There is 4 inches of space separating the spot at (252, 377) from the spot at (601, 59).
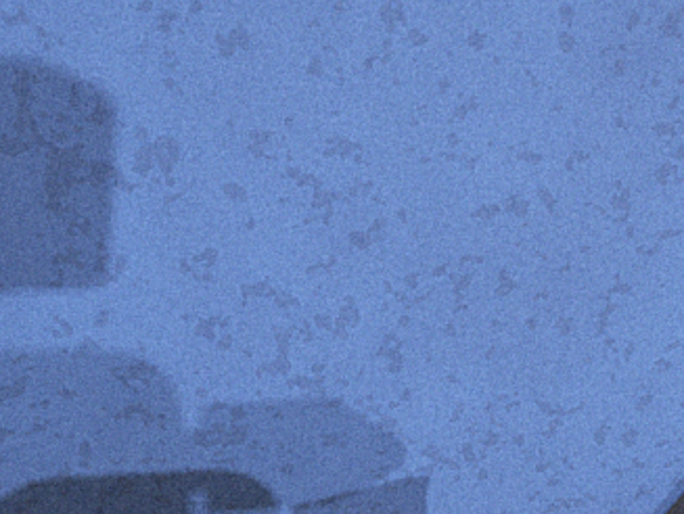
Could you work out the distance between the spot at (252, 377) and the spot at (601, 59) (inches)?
4 inches
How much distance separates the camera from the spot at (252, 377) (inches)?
6 inches
